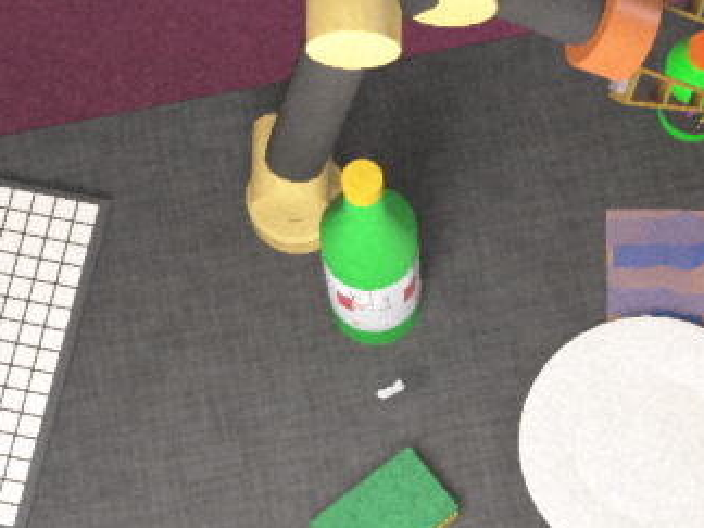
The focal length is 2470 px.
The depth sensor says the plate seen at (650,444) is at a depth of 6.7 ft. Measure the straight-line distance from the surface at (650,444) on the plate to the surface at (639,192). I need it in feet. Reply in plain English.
The surface at (650,444) on the plate and the surface at (639,192) are 0.7 ft apart.
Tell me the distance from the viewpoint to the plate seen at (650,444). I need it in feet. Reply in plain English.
The camera sees the plate seen at (650,444) at a depth of 6.7 ft.
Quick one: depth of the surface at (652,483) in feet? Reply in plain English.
The z-distance from the camera to the surface at (652,483) is 6.7 ft.
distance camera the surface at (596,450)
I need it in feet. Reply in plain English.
The distance between the lens and the surface at (596,450) is 6.7 ft.
